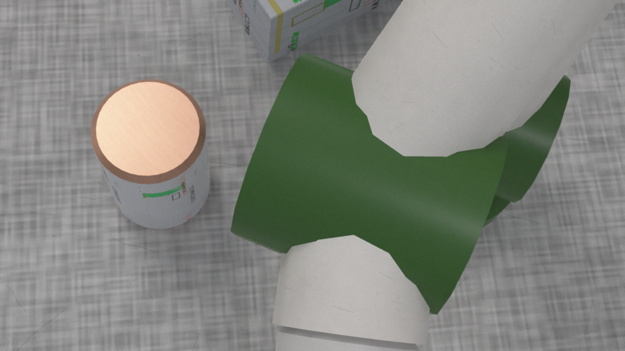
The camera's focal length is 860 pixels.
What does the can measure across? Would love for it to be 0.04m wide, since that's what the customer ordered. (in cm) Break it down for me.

Distance ≈ 55.4 cm
Edge pixels: (97, 159), (207, 148)
Size in pixels = √((207 − 97)² + (159 − 148)²) = 111 px
Physical size = distance × size in pixels / focal length = 55.4 × 111 / 860 = 7.2 cm
